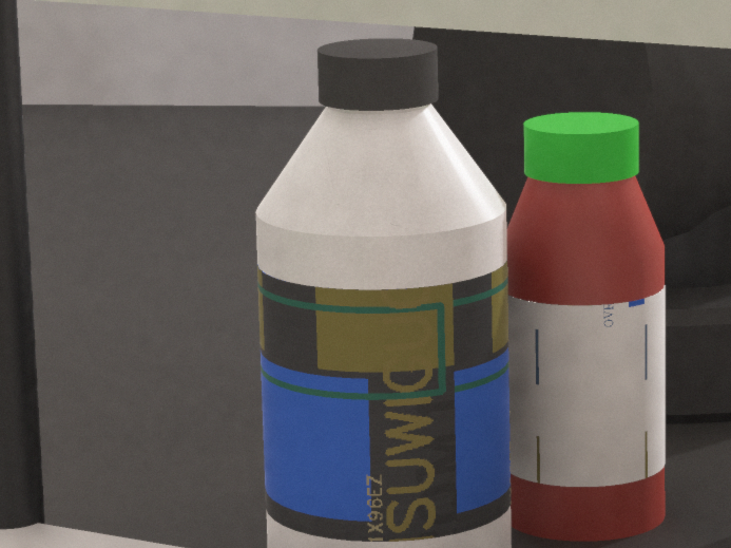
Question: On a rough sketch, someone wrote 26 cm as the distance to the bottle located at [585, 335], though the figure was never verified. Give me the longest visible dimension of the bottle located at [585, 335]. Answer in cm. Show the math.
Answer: Depth ~ 81.9 cm
Edge pixels: (583, 112), (589, 539)
Apparent span = sqrt((589 - 583)**2 + (539 - 112)**2) = 427 px
Focal length ~ 3110 px
Real span = depth * apparent span / focal length = 81.9 * 427 / 3110 = 11.2 cm
